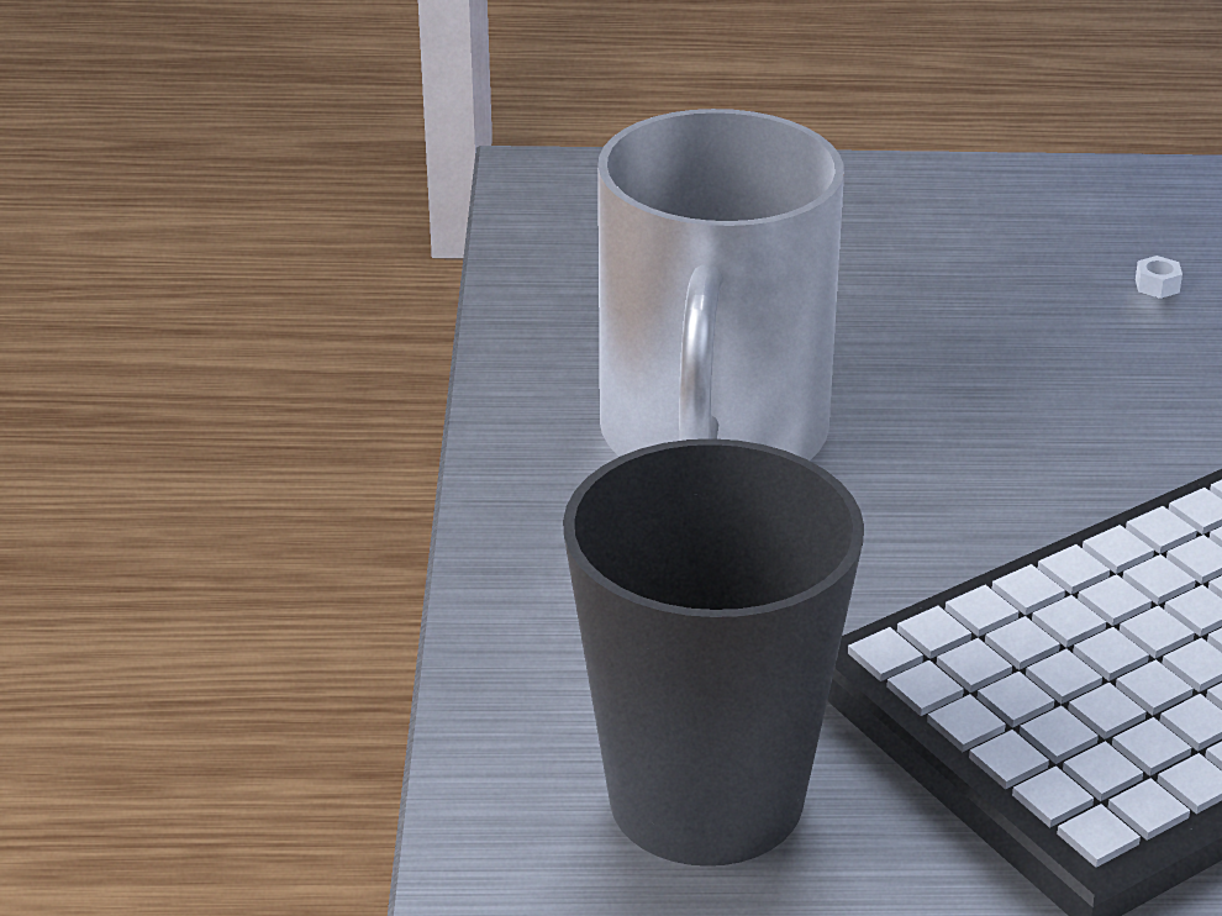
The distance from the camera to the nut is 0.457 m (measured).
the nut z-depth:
0.457 m
